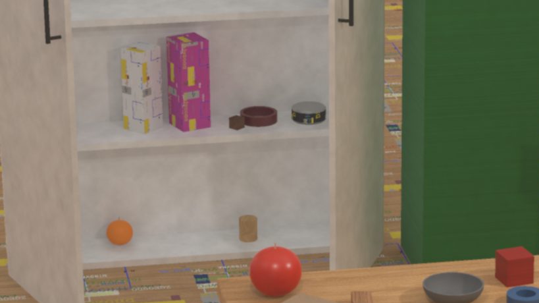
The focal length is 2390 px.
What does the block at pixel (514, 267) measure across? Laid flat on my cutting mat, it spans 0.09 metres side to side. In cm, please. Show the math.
Physical size ≈ 9.0 cm (your figure)
Answer: 9.0 cm
